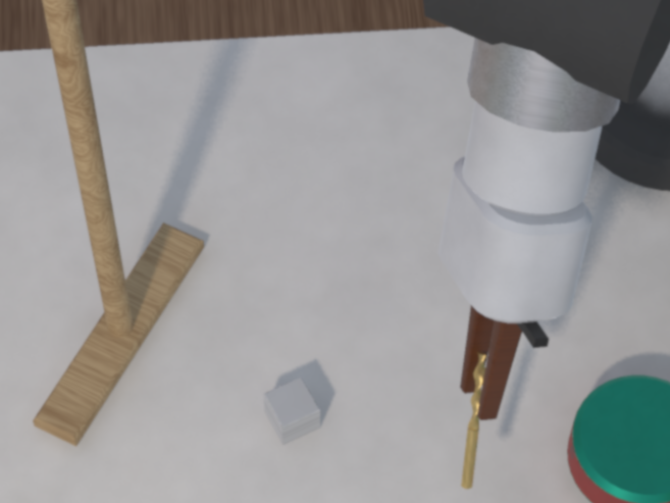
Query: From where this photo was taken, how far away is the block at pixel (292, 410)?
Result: 1128 mm.
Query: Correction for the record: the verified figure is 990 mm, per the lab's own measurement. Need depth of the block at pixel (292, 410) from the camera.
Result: 990 mm.
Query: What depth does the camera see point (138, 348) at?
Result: 1029 mm.
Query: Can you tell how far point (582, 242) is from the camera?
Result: 833 mm.
